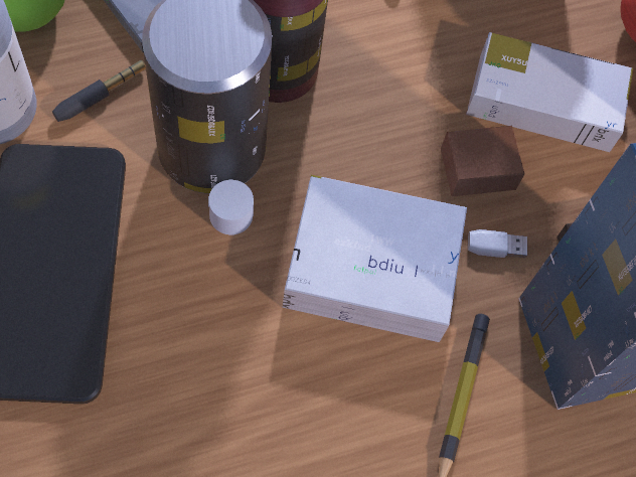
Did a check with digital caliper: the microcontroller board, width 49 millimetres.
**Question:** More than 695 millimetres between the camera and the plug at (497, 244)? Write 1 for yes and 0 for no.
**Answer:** 0

